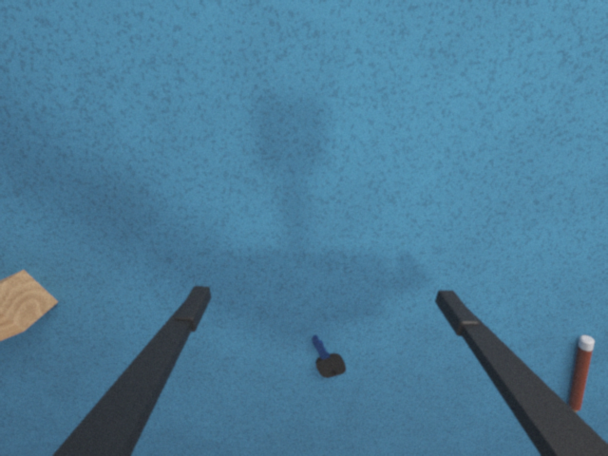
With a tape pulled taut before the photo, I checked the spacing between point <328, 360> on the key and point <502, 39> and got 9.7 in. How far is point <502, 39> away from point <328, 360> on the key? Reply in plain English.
A straight line from point <328, 360> on the key to point <502, 39> would be 9.7 in long.
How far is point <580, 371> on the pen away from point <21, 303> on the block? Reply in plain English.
Point <580, 371> on the pen and point <21, 303> on the block are 17.7 in apart.
